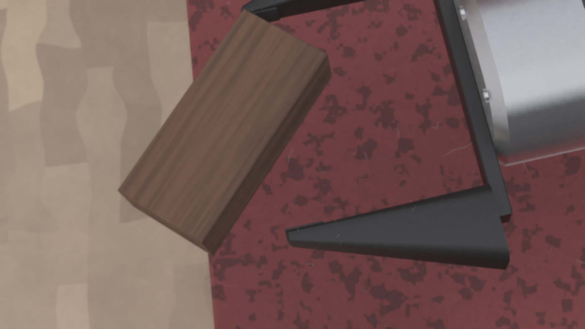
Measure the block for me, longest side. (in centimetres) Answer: 8.8 centimeters
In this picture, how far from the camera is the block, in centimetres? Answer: 37.6 centimeters
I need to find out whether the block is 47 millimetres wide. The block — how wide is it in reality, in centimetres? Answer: 4.4 centimeters
